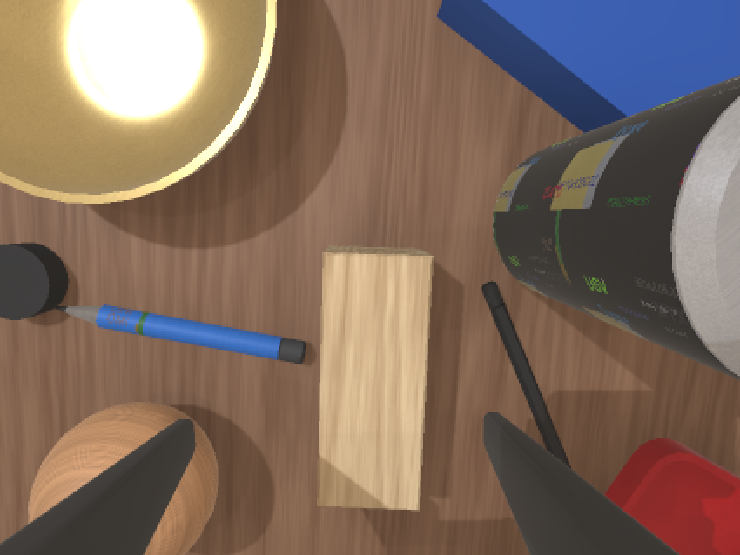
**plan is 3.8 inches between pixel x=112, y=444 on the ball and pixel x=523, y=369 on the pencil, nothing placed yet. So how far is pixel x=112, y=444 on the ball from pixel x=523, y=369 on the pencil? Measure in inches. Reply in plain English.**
Pixel x=112, y=444 on the ball and pixel x=523, y=369 on the pencil are 6.5 inches apart.

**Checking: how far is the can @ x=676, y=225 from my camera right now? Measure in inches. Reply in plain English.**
The camera is separated from the can @ x=676, y=225 by 3.2 inches.

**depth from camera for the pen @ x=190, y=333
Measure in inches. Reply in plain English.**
The camera sees the pen @ x=190, y=333 at a depth of 7.6 inches.

